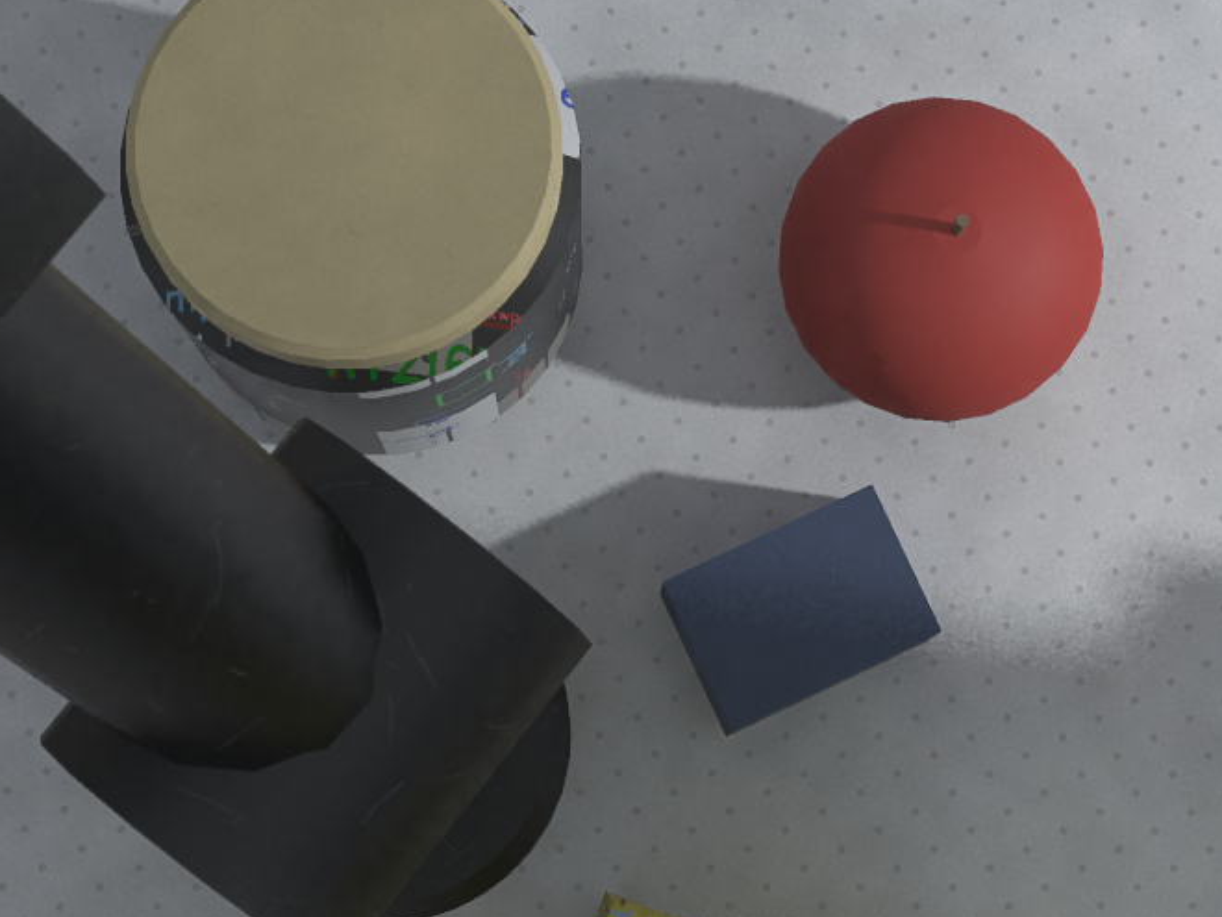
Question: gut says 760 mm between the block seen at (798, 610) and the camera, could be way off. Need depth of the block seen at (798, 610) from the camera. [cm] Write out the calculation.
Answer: True span: about 5.0 cm
Opposite edges: (690, 661), (907, 560)
Span in pixels = sqrt((907 - 690)^2 + (661 - 560)^2) = 239 px
Focal length: about 3270 px
Depth = focal length * true span / span in pixels = 3270 * 5.0 / 239 = 68.4 cm
